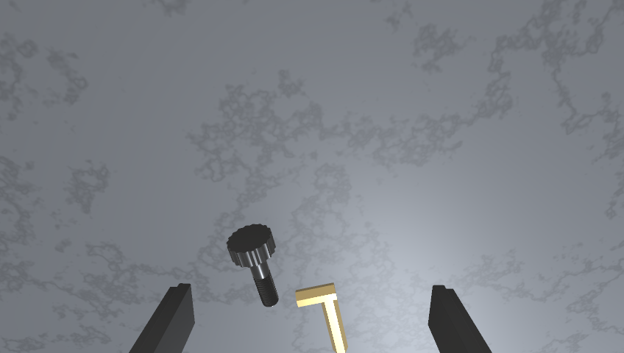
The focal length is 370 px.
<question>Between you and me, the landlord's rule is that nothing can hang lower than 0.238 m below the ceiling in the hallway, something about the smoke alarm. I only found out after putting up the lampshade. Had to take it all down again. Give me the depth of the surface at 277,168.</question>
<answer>0.15 m.</answer>
